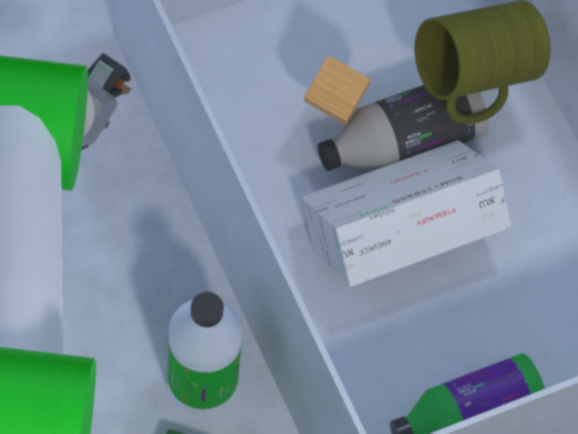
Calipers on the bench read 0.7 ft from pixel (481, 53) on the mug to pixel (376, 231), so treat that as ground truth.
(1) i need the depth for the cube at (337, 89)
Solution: About 8.3 ft
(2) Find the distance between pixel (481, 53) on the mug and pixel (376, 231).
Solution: 0.7 ft
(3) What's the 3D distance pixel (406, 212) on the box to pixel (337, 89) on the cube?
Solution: About 0.5 ft
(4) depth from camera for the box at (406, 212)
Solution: About 8.1 ft
